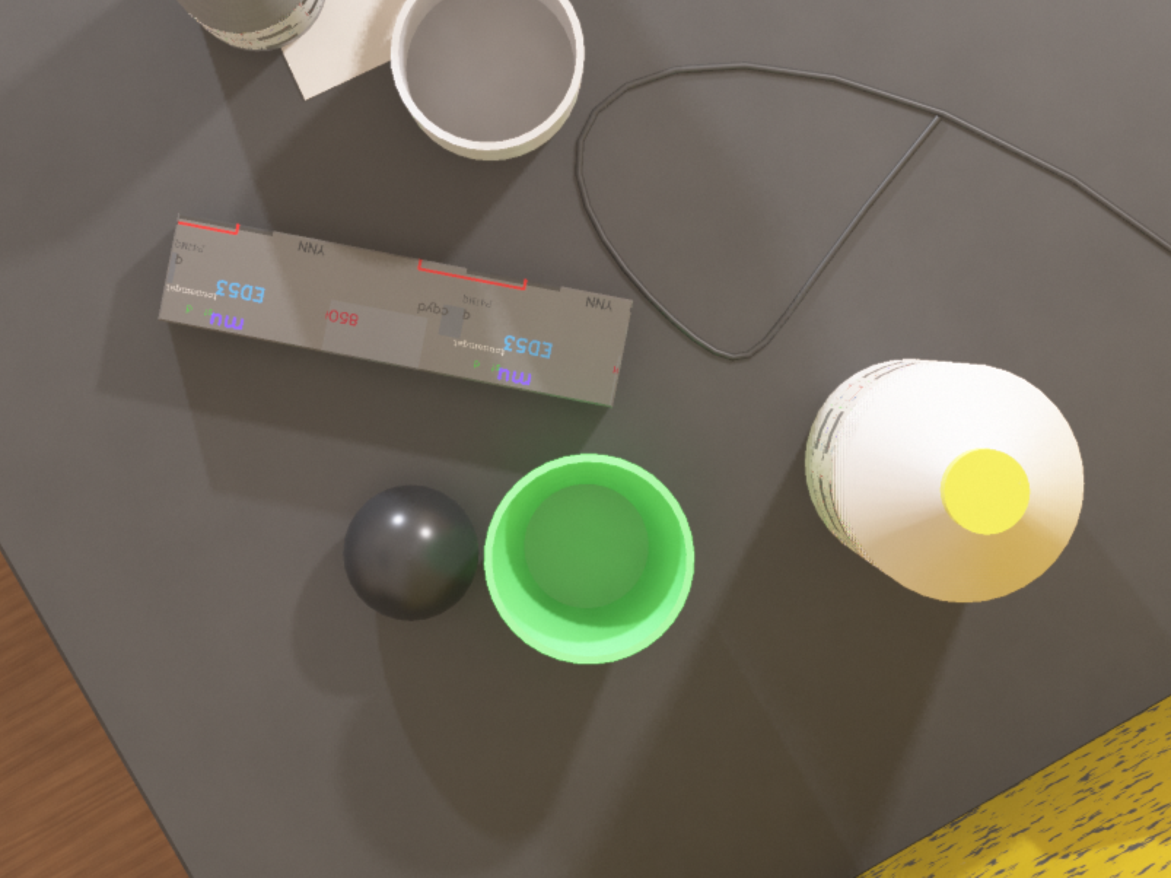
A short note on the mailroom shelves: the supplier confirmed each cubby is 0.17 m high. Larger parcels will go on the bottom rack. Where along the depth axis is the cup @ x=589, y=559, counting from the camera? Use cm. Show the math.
Physical span ≈ 8.4 cm
Opposite edges: (490, 591), (688, 526)
Span in pixels = sqrt((688 - 490)^2 + (591 - 526)^2) = 208 px
Focal length ≈ 4190 px
Depth = focal length * physical span / span in pixels = 4190 * 8.4 / 208 = 169.2 cm
